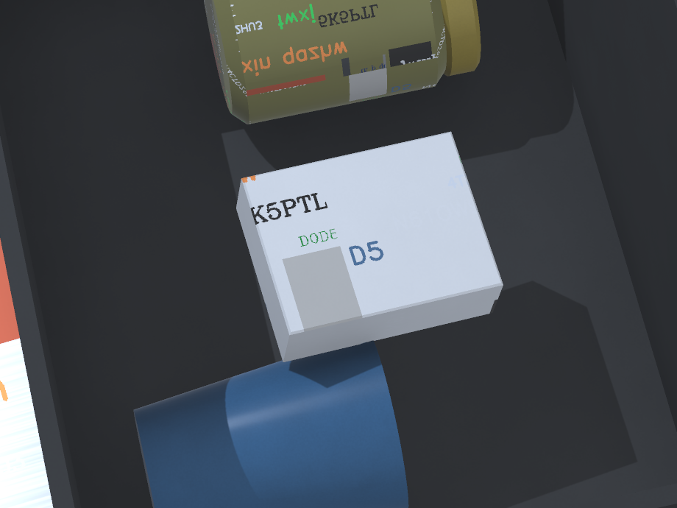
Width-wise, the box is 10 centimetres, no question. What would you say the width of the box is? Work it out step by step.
Real size: about 10.0 cm (given)
No estimate is needed, so the answer is 10.0 cm.
